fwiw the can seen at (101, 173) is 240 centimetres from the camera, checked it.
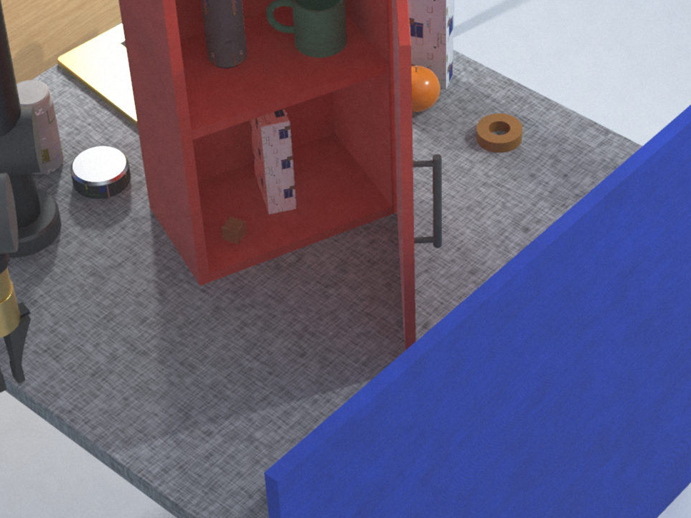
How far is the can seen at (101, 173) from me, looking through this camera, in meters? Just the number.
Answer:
2.4
